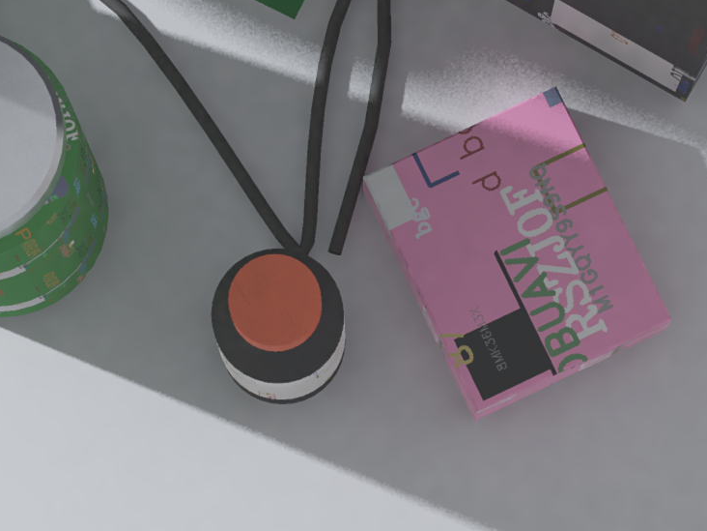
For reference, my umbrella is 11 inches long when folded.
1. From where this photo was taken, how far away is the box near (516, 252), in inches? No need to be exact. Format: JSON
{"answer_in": 45}
